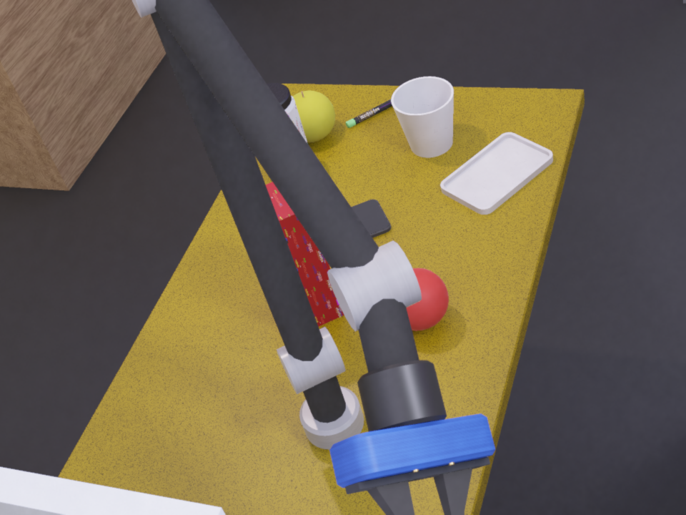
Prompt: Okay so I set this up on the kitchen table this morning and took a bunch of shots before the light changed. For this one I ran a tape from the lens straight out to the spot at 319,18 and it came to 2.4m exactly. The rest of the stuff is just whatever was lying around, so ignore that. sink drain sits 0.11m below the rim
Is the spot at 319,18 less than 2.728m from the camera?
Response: Yes

